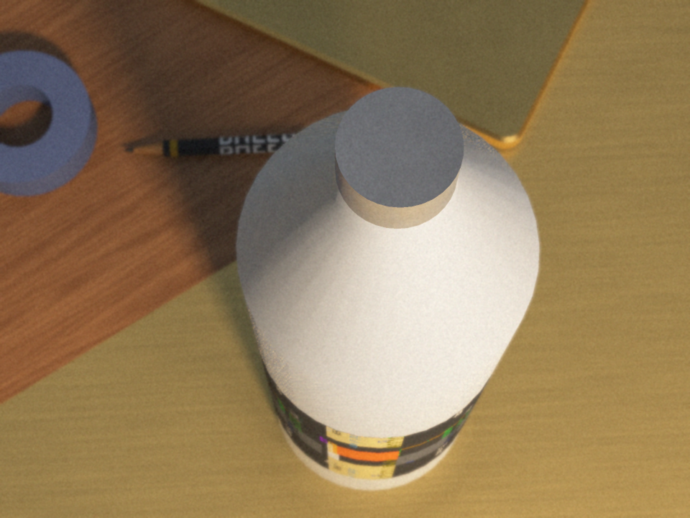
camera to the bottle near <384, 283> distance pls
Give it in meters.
0.333 m
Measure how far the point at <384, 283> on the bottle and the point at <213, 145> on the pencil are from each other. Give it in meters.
0.308 m
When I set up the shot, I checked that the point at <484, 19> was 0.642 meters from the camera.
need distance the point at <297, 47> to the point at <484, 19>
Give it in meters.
0.093 m
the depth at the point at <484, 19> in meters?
0.642 m
